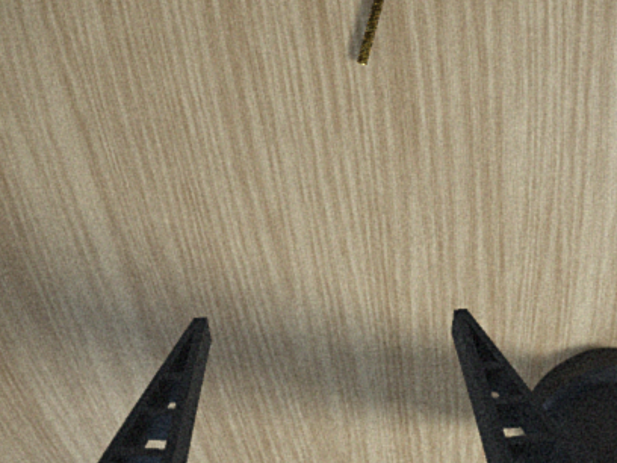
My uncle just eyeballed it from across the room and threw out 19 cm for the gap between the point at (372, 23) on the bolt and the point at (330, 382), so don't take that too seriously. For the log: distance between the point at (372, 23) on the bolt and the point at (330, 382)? I'd say 21 cm.
